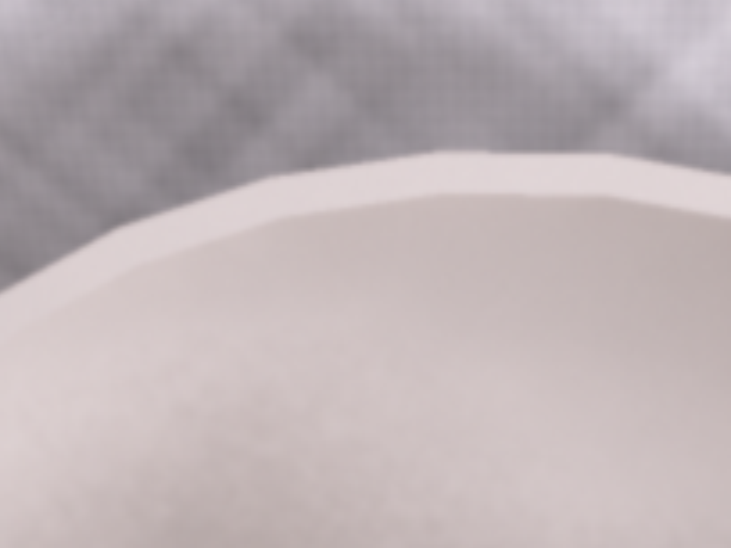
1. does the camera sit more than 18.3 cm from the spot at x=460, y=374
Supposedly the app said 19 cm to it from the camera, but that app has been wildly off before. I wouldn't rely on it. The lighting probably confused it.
Nope
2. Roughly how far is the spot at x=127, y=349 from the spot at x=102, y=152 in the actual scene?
2.1 cm
